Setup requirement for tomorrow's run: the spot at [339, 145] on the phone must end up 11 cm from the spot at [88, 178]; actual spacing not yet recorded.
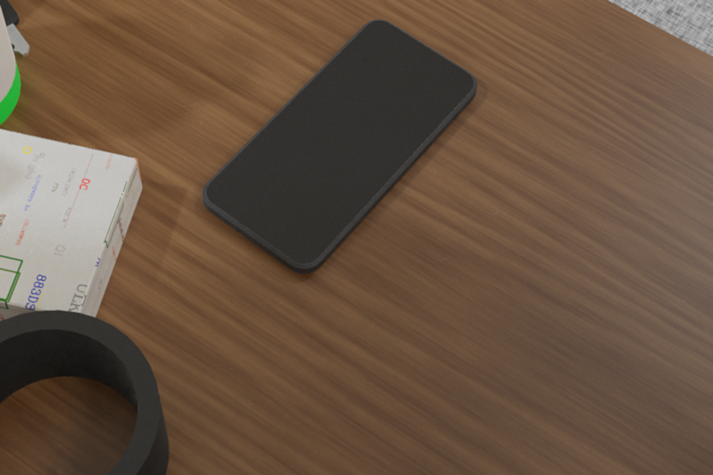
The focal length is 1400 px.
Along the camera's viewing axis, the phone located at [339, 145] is 68.9 cm out.
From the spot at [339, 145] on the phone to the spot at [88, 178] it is 12.3 cm.
